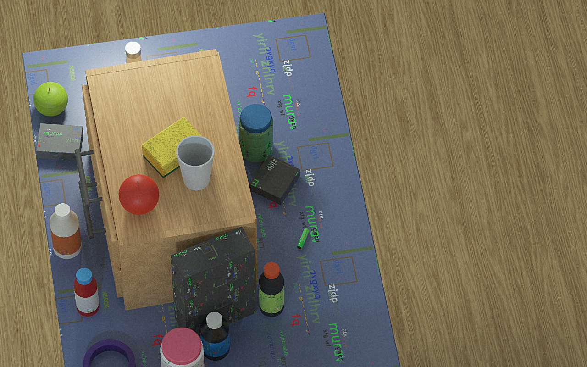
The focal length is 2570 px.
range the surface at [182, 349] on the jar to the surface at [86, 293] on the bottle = 23 cm
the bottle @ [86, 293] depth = 493 cm
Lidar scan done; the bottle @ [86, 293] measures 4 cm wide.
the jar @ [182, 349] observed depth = 450 cm
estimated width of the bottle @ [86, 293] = 4 cm
